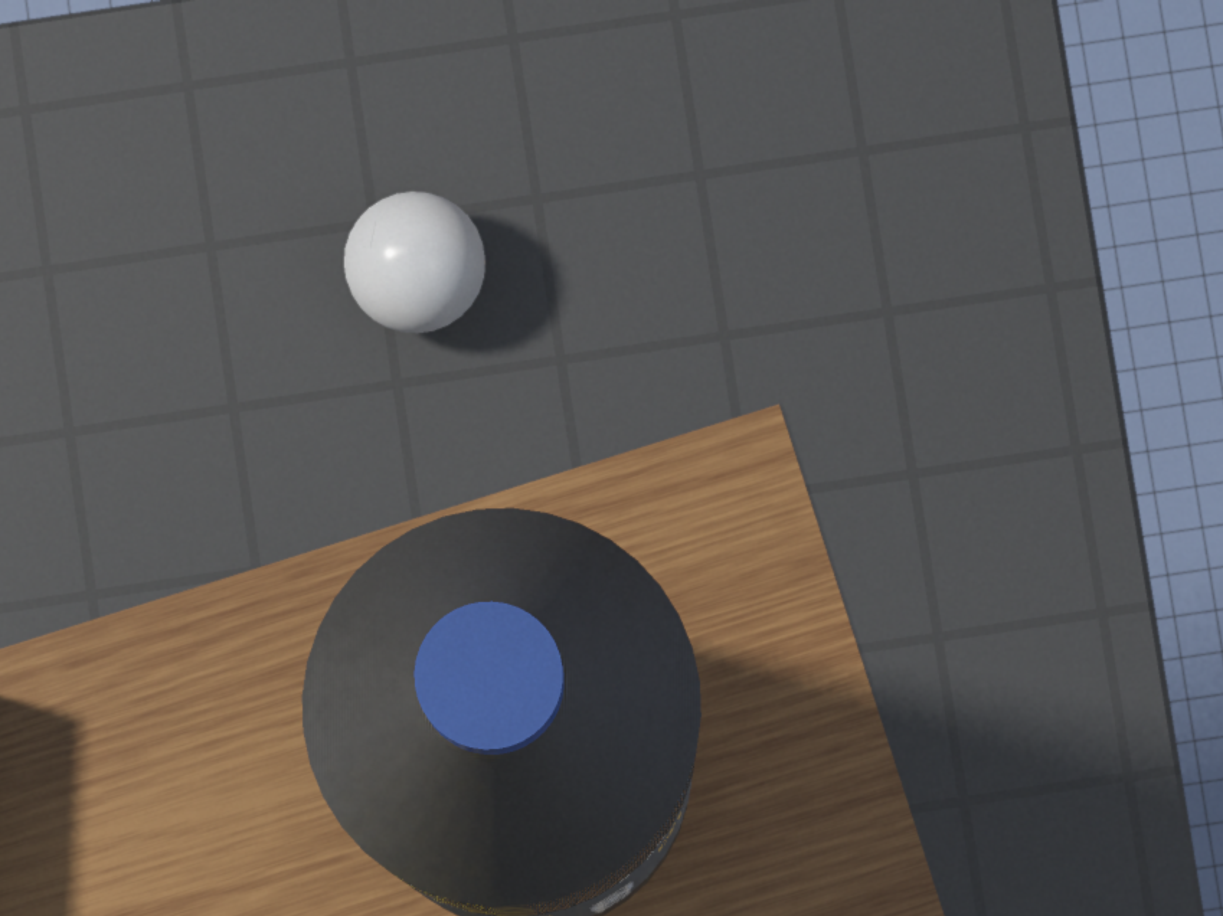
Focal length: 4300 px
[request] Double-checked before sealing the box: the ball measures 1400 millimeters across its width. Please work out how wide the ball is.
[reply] Roughly 38 millimeters. The 1400 millimeters figure must have the wrong number or unit.
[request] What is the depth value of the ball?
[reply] Approx. 1153 millimeters.
